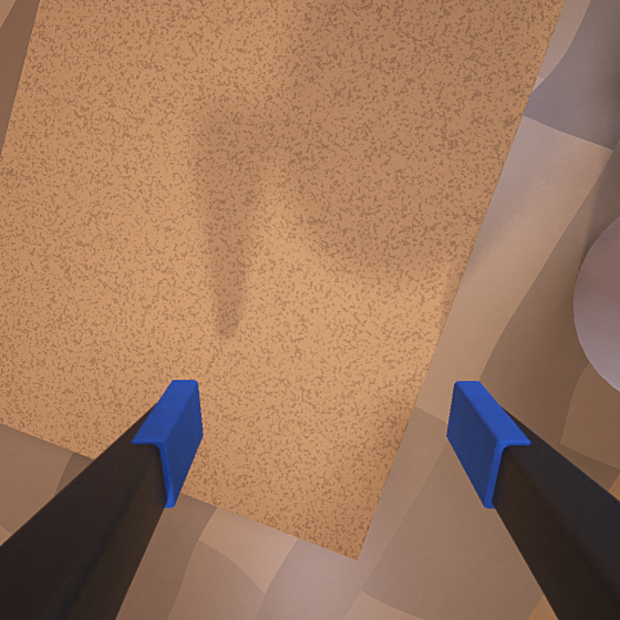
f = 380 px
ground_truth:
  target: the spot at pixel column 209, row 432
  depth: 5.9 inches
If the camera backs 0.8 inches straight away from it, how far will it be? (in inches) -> 6.7 inches
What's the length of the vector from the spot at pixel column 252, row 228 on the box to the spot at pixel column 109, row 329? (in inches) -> Approximately 2.8 inches
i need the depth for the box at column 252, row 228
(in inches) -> Approximately 5.6 inches
